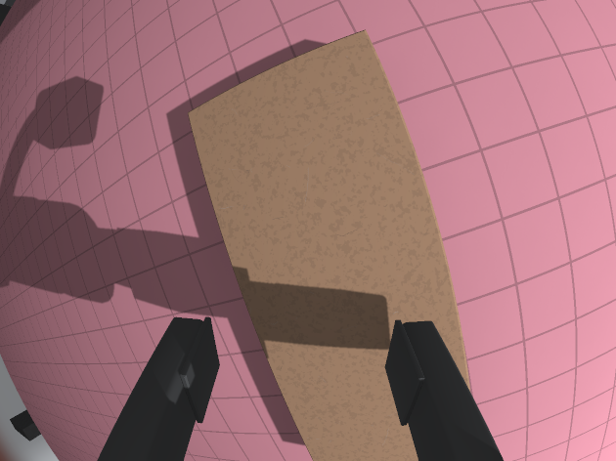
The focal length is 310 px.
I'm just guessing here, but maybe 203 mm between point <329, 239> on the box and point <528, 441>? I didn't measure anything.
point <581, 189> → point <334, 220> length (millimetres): 115
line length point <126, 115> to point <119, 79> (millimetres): 30
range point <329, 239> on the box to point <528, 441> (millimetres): 173
